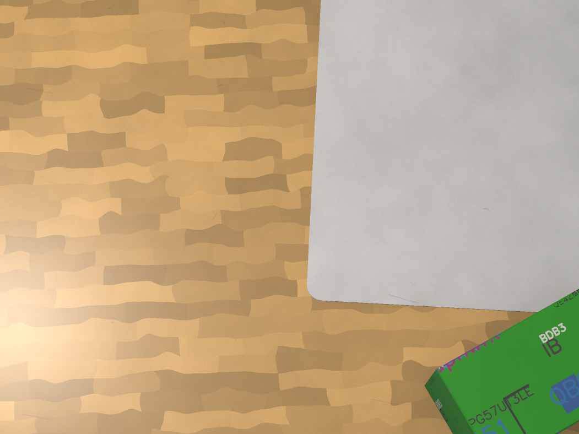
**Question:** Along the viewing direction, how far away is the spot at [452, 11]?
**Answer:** 962 mm

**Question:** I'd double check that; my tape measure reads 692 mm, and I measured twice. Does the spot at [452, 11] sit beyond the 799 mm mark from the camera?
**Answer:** No

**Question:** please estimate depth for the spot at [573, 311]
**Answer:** 600 mm

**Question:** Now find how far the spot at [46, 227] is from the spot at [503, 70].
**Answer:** 243 mm

